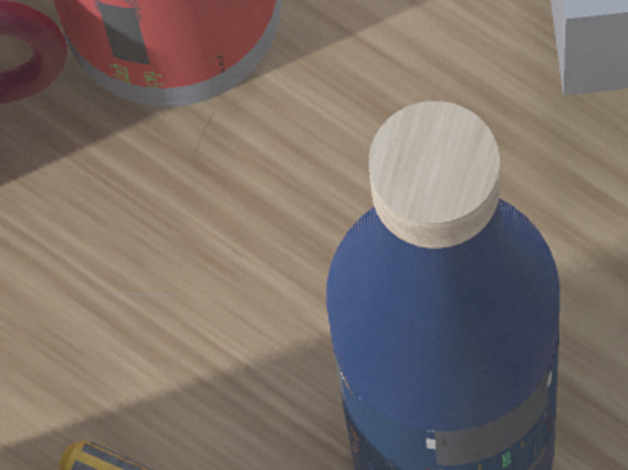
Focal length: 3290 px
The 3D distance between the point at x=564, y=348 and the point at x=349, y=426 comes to 94 millimeters.
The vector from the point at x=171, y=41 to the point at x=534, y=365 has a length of 187 millimeters.
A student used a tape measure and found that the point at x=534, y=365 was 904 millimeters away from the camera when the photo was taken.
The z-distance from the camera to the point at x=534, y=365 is 904 millimeters.
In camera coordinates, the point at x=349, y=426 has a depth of 989 millimeters.
